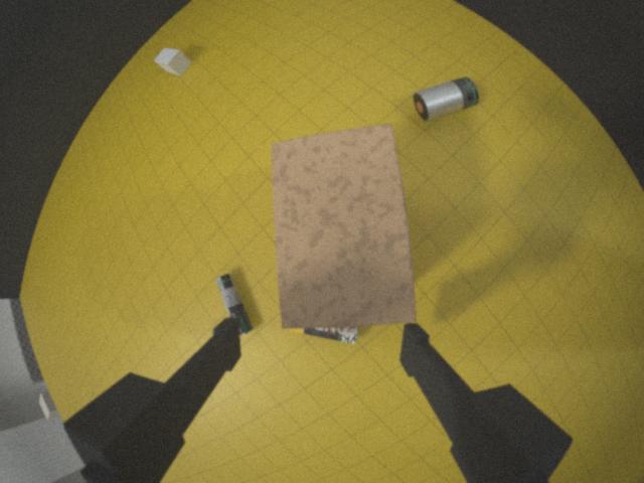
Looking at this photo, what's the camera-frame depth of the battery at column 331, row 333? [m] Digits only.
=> 0.176
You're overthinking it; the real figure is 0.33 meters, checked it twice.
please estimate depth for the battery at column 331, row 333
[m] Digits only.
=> 0.33
